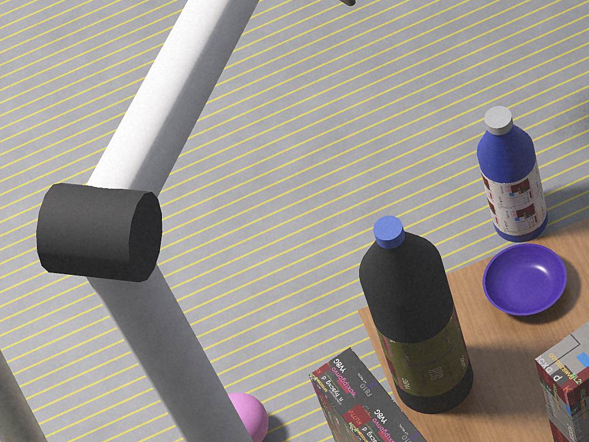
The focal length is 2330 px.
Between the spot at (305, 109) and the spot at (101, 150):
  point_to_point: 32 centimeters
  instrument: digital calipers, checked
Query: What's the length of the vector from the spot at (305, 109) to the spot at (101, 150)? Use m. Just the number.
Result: 0.32
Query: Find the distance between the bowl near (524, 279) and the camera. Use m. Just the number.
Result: 3.28
